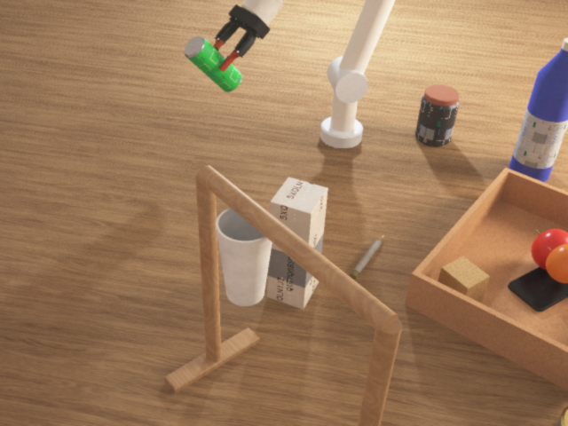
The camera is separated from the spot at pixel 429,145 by 153 cm.
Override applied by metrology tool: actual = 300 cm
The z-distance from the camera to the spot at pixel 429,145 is 300 cm.
